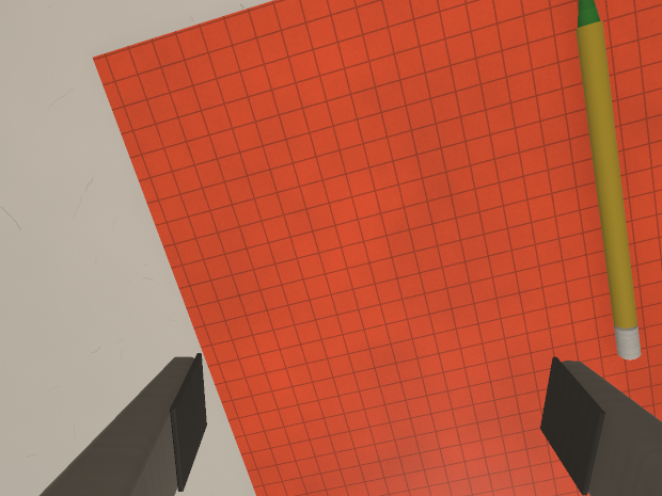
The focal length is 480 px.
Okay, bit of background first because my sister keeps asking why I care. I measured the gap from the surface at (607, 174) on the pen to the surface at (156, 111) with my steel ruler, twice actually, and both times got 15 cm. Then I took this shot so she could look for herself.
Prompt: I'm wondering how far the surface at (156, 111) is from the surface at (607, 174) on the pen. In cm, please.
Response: 15 cm.

